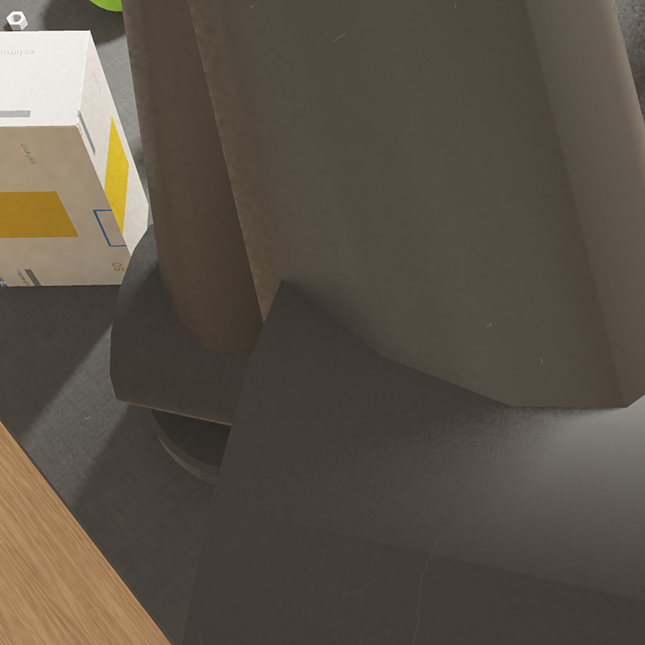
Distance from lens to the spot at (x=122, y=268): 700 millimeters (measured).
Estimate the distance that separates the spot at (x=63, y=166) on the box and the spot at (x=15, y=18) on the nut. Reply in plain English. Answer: The spot at (x=63, y=166) on the box and the spot at (x=15, y=18) on the nut are 372 millimeters apart.
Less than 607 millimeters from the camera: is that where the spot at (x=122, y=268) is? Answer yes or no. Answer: no
